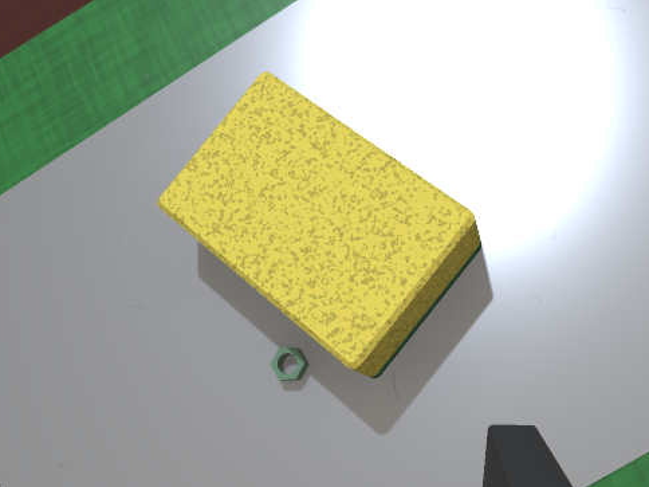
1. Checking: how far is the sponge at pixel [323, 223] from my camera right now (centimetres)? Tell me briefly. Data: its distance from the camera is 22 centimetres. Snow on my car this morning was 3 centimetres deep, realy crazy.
Depth: 22 cm.
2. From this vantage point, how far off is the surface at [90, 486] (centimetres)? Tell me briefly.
The depth is 25.3 cm.
